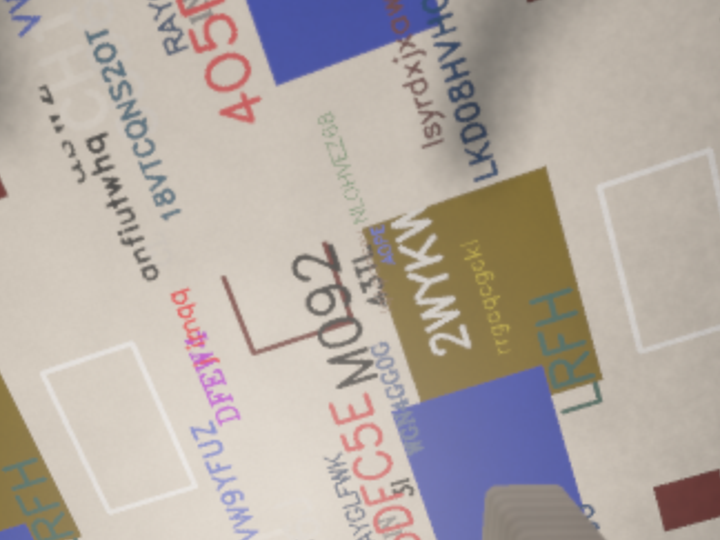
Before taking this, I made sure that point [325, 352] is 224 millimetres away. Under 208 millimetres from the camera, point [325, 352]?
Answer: No
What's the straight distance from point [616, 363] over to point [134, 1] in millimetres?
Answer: 138 millimetres
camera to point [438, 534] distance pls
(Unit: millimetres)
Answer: 243 millimetres
